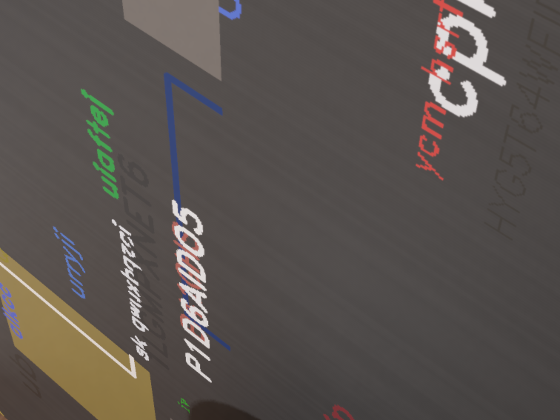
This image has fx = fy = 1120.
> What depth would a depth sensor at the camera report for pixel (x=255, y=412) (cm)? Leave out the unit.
22
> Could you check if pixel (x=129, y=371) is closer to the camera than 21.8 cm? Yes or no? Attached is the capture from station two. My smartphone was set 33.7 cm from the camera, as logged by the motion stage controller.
no
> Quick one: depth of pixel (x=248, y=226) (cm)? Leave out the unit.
17.8
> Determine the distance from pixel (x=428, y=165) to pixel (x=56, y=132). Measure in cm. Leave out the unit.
9.3
